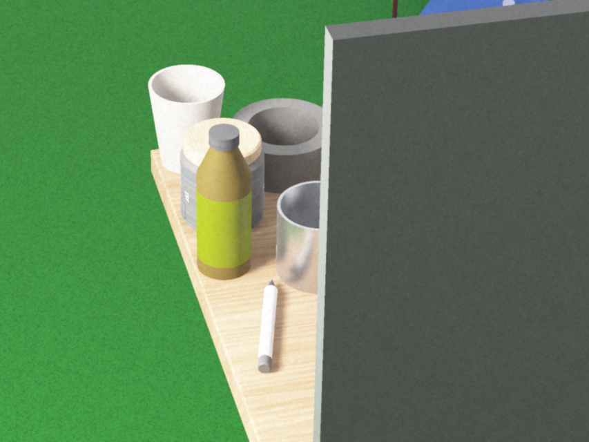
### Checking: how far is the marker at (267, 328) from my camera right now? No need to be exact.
about 213 centimeters

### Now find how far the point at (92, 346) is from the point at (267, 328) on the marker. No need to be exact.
about 104 centimeters

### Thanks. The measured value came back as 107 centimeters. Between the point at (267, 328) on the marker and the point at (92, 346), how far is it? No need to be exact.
107 centimeters

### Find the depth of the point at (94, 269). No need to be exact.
about 337 centimeters

